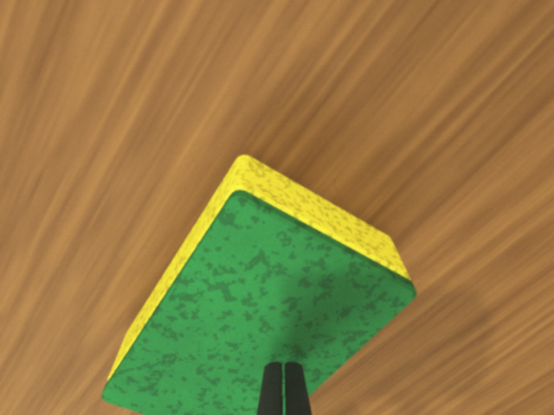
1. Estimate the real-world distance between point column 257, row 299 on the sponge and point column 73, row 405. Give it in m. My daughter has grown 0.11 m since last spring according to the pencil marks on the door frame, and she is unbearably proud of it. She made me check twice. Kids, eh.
About 0.149 m
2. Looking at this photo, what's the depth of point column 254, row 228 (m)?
About 0.111 m
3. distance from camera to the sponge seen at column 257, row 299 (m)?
About 0.125 m
